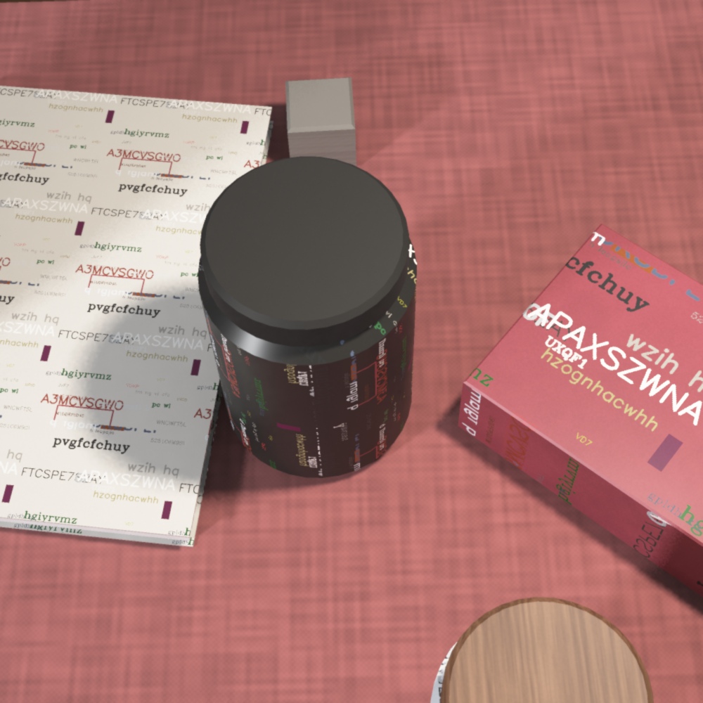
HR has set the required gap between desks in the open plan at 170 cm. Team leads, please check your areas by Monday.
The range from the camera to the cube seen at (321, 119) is 55 cm.
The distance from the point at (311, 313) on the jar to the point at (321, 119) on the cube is 17 cm.
